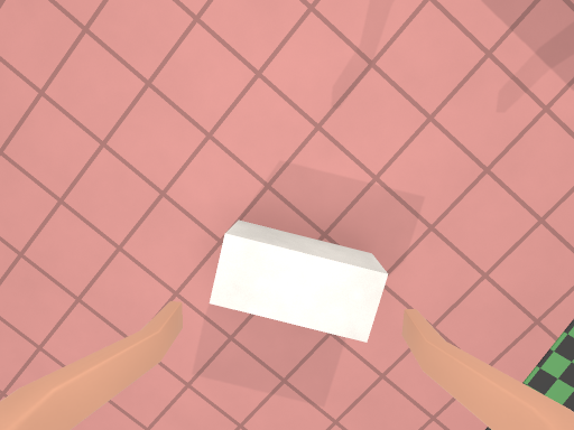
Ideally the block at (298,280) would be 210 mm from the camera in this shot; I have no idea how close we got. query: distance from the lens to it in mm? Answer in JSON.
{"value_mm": 218}

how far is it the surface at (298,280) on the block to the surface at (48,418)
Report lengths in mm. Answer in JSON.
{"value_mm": 146}

